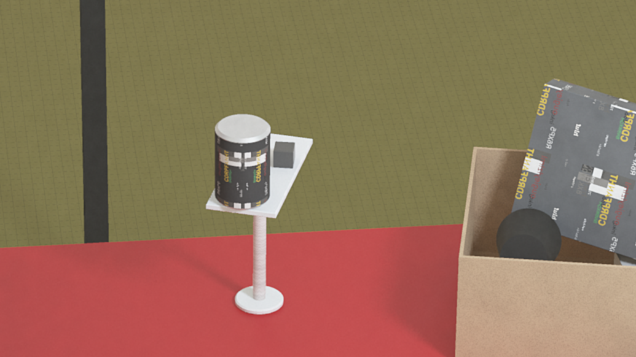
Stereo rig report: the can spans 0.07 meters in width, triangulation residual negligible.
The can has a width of 0.07 meters.
